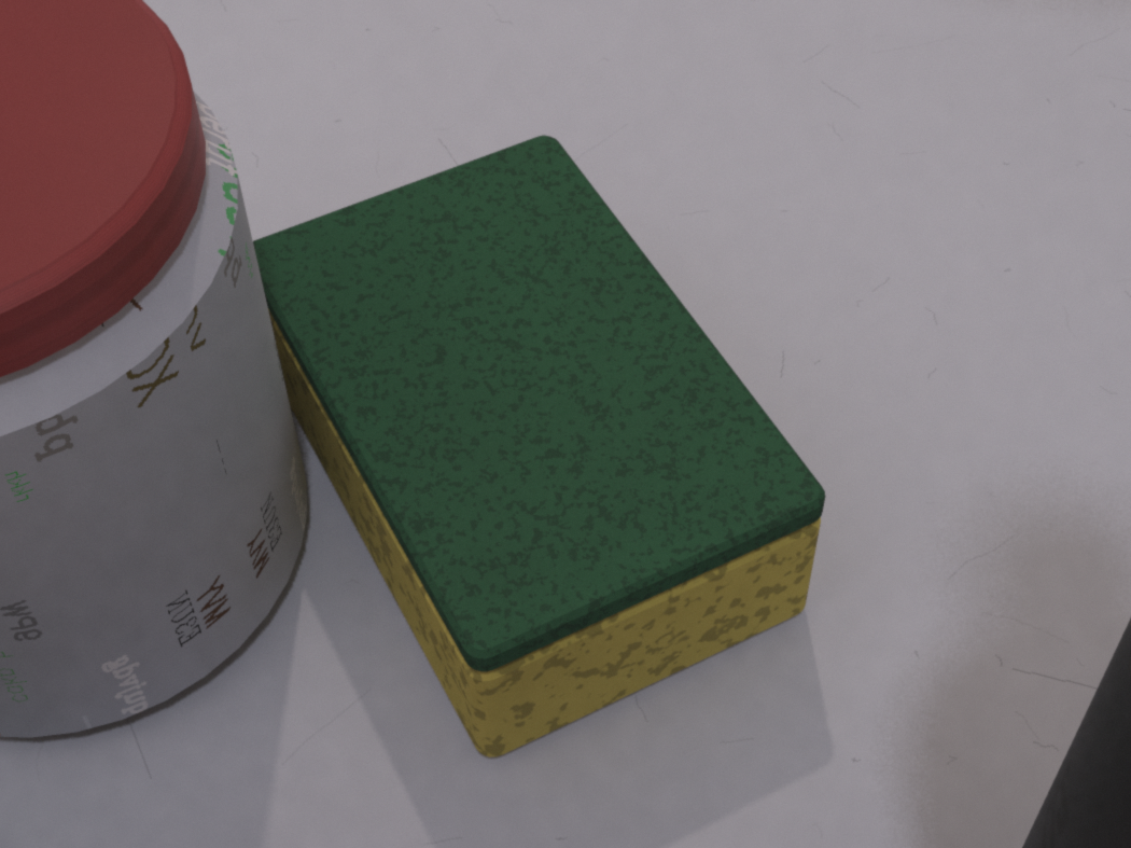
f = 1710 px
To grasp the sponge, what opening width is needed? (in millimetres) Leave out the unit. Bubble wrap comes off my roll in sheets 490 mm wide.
71
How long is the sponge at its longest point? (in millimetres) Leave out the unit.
106
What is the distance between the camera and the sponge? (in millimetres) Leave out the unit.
289
